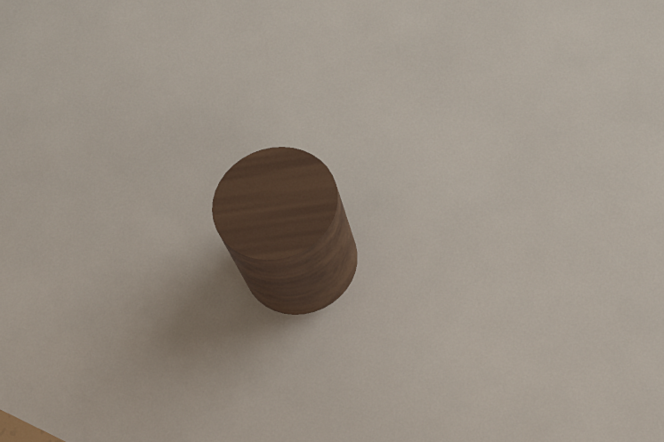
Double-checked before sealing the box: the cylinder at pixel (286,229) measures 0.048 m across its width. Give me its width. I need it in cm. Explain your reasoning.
Real size = 4.8 cm (your figure)
No estimate is needed, so the answer is 4.8 cm.
